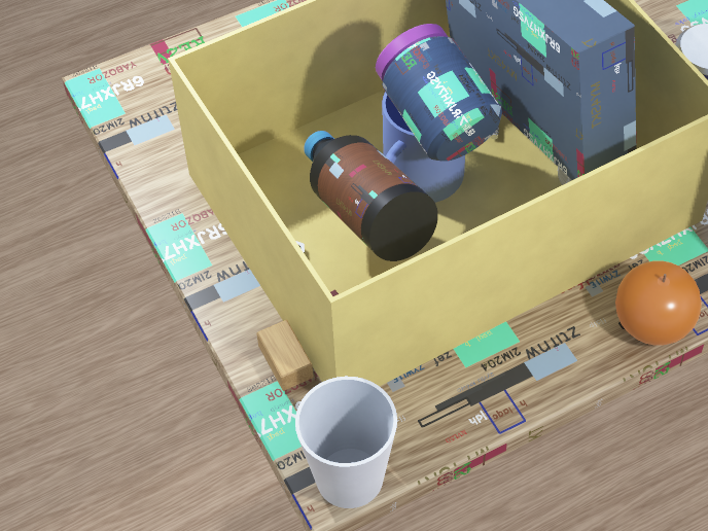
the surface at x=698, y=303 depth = 1.37 m
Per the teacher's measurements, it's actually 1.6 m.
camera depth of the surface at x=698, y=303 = 1.6 m
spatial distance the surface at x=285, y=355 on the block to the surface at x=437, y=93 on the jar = 0.31 m
